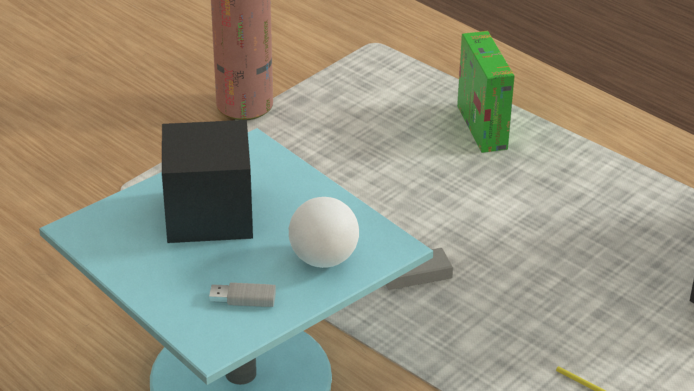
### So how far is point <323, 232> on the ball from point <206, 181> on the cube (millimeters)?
About 88 millimetres

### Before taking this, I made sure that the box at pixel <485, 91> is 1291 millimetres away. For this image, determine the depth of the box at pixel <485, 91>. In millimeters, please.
1291 millimetres

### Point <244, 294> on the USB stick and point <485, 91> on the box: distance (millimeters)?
About 416 millimetres

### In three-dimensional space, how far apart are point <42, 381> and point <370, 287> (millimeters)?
About 278 millimetres

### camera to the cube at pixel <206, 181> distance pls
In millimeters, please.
About 981 millimetres

